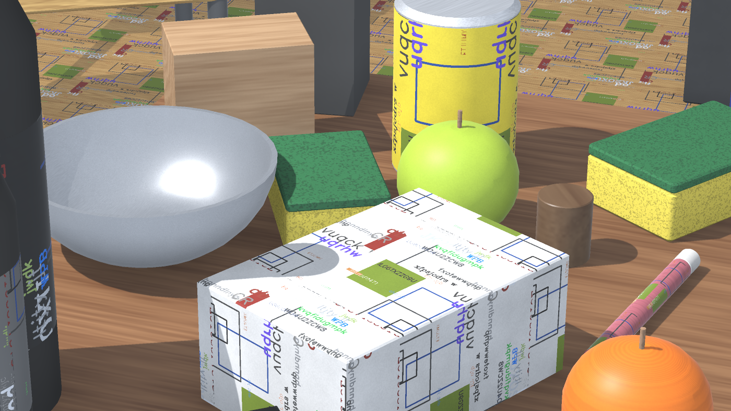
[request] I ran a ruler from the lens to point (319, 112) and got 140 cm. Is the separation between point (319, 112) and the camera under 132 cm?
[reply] no
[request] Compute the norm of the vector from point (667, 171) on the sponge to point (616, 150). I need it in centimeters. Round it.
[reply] ~4 cm
